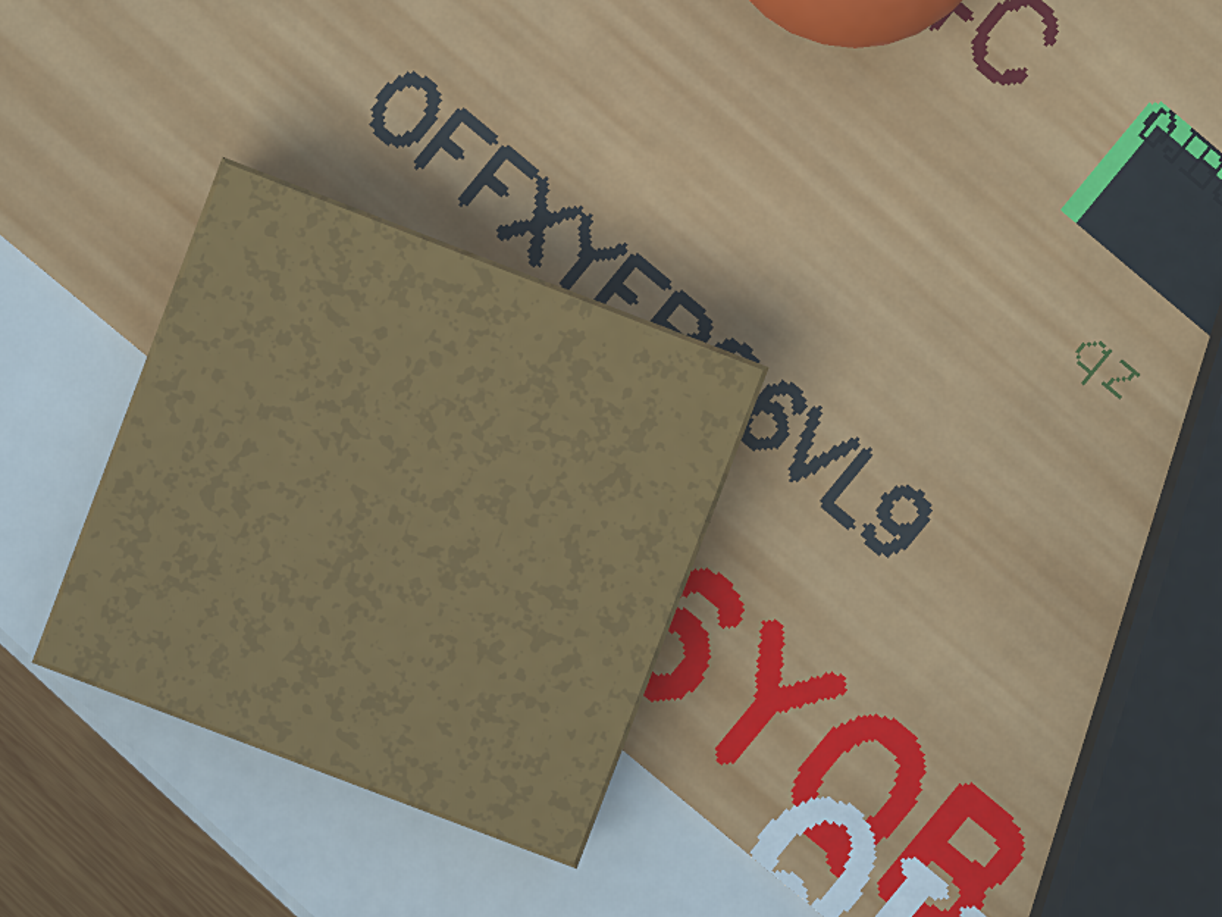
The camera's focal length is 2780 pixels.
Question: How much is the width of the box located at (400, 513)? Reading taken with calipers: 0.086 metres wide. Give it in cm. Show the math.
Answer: Physical size = 8.6 cm (as stated)
No estimate is needed, so the answer is 8.6 cm.
